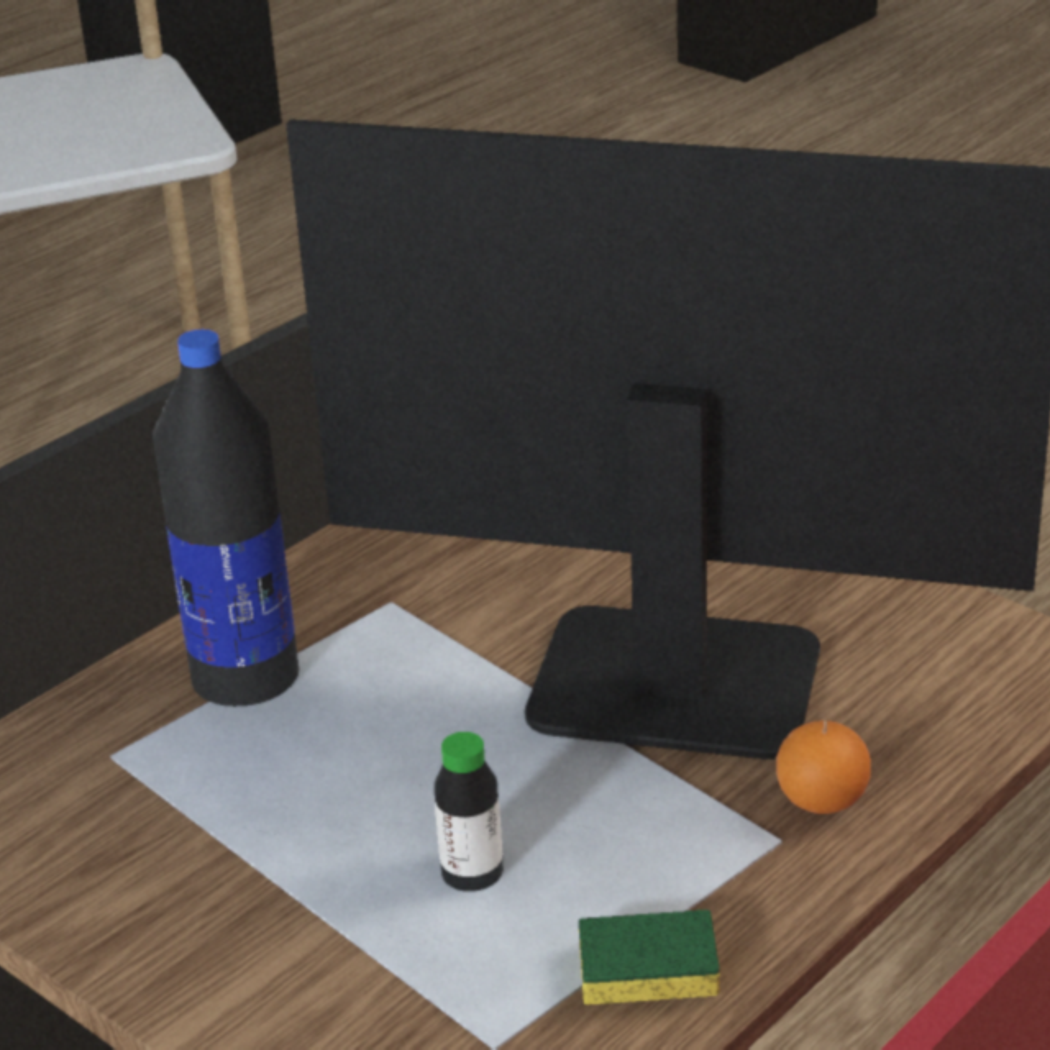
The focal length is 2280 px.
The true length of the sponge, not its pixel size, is 0.09m.
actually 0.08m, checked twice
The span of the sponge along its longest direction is 0.08m.
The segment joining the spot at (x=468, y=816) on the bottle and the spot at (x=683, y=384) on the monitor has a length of 0.31m.
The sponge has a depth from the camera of 1.35m.
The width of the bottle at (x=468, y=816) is 0.04m.
